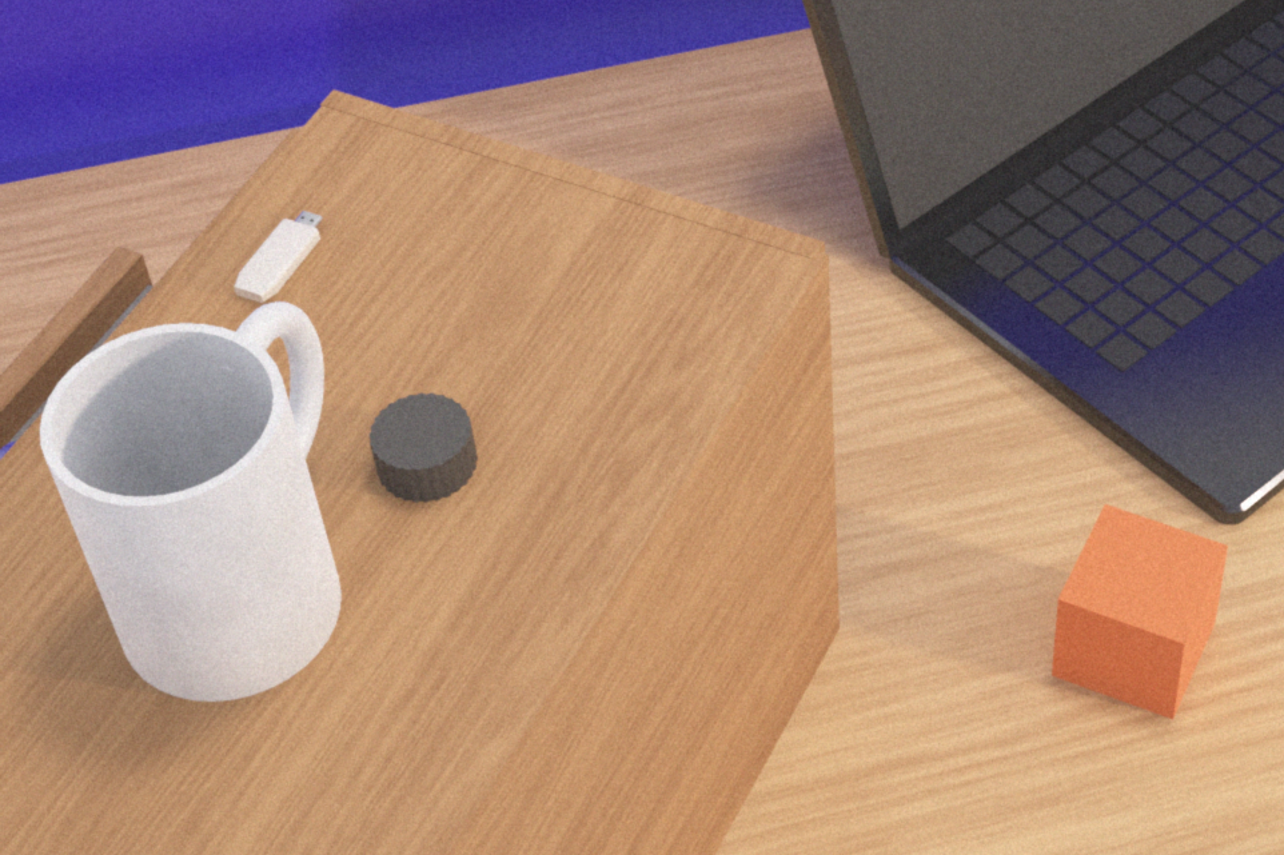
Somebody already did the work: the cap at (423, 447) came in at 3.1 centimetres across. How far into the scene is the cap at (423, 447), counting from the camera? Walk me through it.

Actual size = 3.1 cm (given)
Edge pixels: (374, 458), (473, 436)
Size in pixels = √((473 − 374)² + (458 − 436)²) = 101 px
Focal length ≈ 2410 px
Distance = focal length × actual size ÷ size in pixels = 2410 × 3.1 ÷ 101 = 74.0 cm
